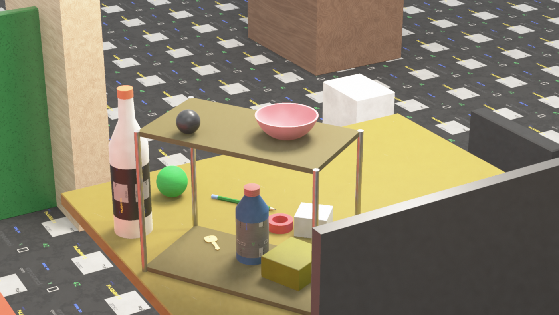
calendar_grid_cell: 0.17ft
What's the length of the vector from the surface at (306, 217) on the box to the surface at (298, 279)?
The direct distance between the surface at (306, 217) on the box and the surface at (298, 279) works out to 0.7ft.
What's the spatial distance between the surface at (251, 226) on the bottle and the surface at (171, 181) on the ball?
In the real scene, the surface at (251, 226) on the bottle and the surface at (171, 181) on the ball are separated by 1.1ft, point to point.
